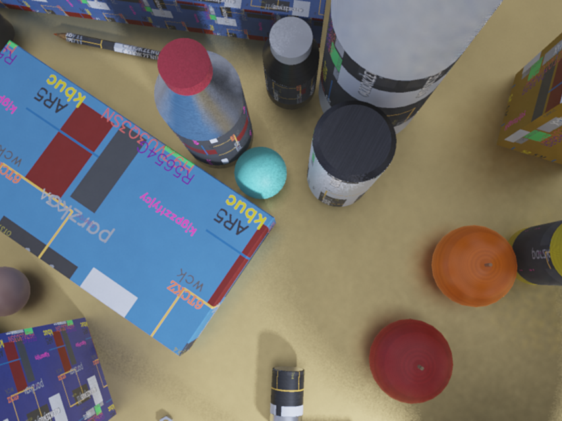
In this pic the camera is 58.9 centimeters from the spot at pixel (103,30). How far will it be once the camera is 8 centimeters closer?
50.9 centimeters
